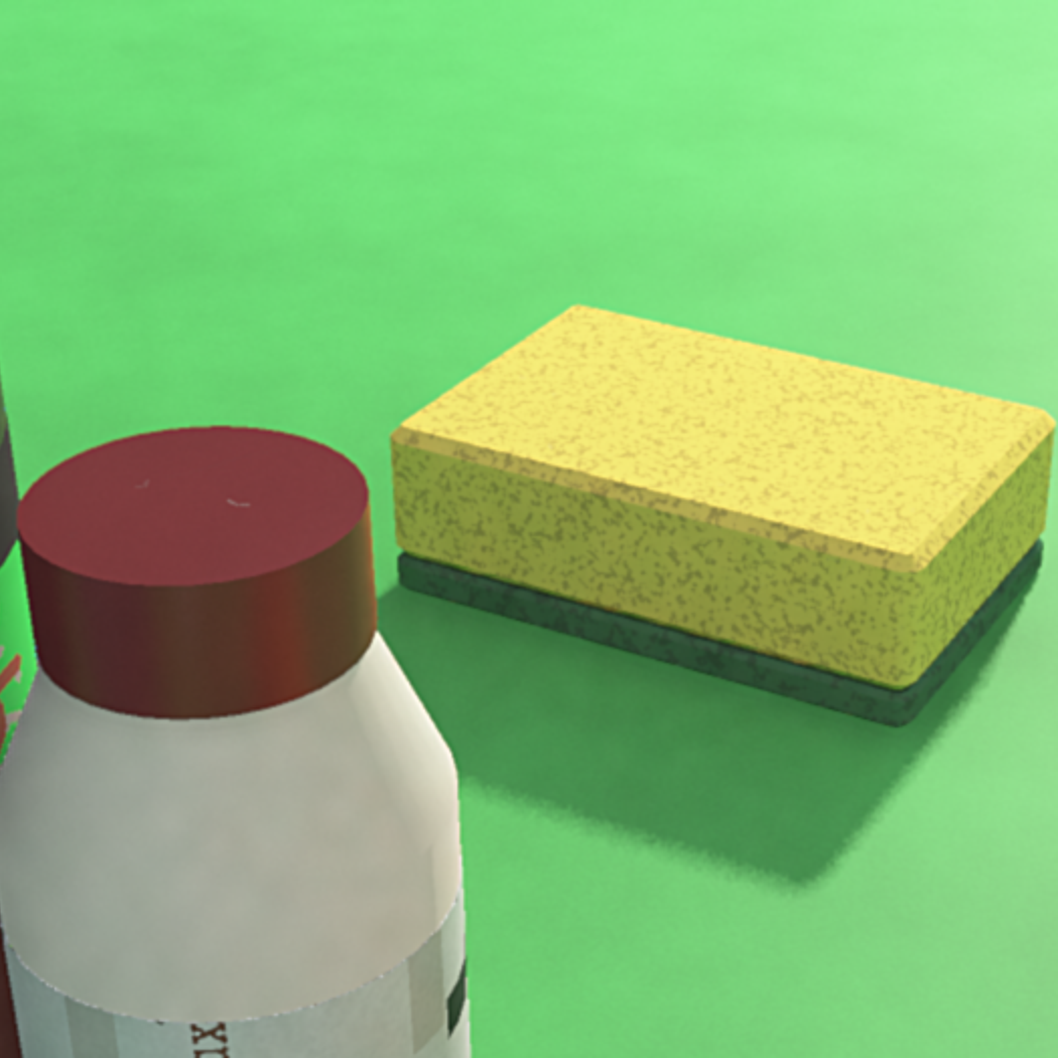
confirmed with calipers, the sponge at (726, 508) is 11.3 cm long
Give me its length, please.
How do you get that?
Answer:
Actual size = 11.3 cm, as given
So the length is 11.3 cm.
